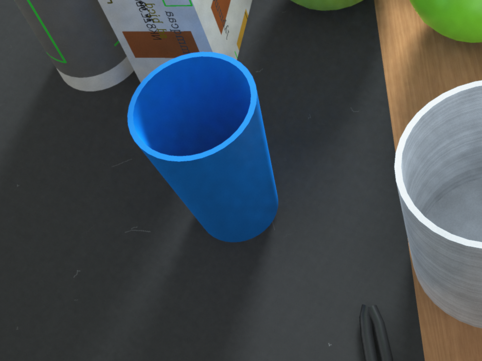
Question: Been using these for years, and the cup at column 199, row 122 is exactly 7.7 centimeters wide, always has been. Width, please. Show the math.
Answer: True size = 7.7 cm (from the question)
There's nothing to calculate: the width is 7.7 cm.
